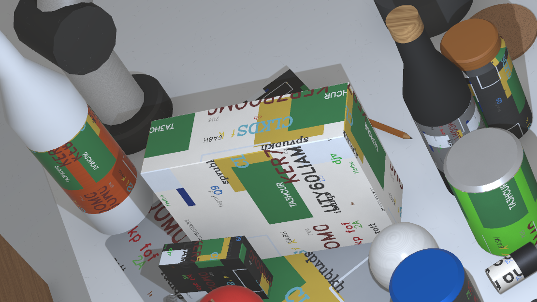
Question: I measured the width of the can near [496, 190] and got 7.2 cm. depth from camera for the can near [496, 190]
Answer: 113.1 cm

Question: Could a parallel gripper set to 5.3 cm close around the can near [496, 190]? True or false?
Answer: false

